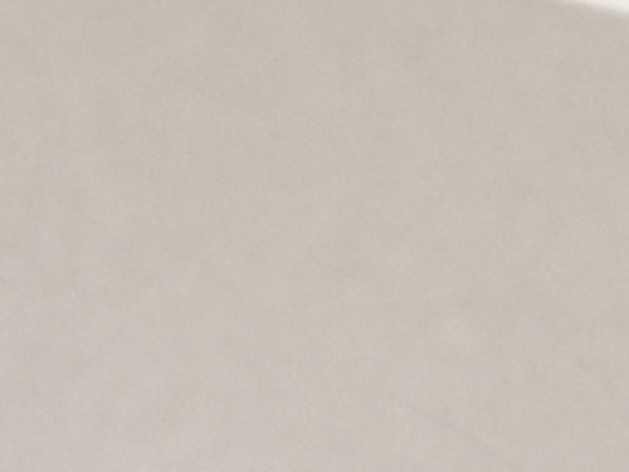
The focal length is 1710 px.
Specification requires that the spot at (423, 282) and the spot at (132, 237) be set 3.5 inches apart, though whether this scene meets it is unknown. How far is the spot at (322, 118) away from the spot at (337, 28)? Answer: 0.3 inches or so.
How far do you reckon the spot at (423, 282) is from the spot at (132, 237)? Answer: 0.9 inches or so.
